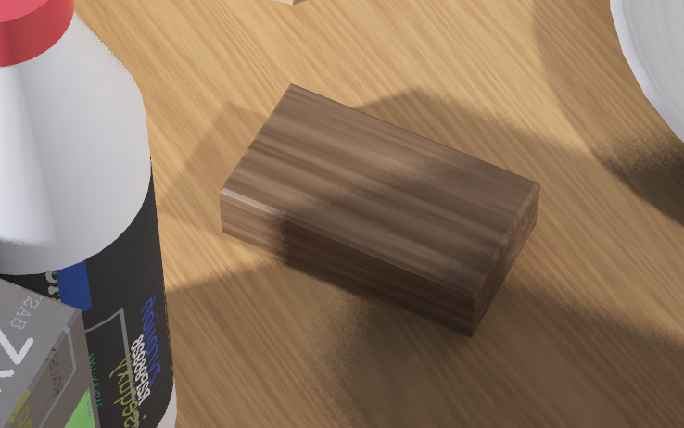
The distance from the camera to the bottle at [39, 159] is 19.1 in.
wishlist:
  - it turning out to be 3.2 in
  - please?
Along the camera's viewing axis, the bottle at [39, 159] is 19.1 in out.
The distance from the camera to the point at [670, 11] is 26 in.
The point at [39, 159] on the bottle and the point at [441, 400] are 6.2 in apart.
